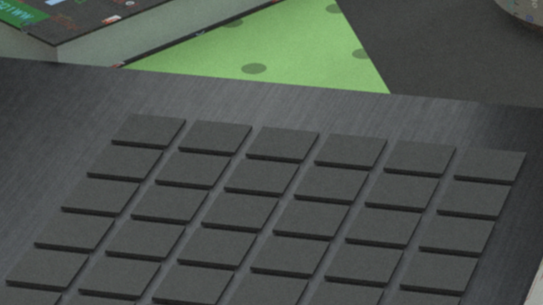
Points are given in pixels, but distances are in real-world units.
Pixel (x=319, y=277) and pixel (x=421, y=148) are 7 centimetres apart.
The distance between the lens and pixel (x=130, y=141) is 71 centimetres.
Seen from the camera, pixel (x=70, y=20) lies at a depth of 77.4 centimetres.
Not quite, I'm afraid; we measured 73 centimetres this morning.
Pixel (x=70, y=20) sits 73 centimetres from the camera.
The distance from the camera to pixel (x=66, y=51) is 72.2 centimetres.
